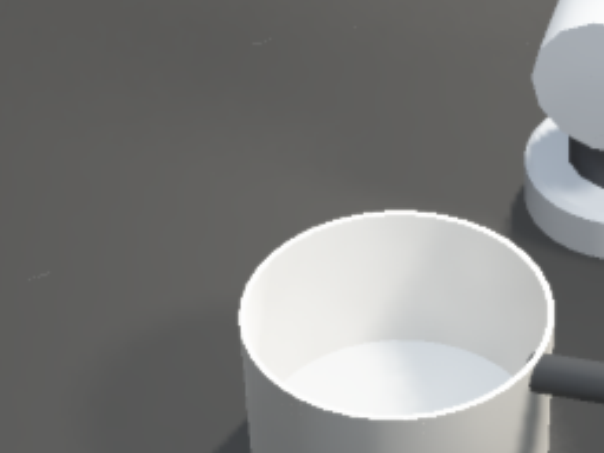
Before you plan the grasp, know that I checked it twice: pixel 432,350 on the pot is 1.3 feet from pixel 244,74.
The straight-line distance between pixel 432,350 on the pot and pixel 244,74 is 1.3 feet.
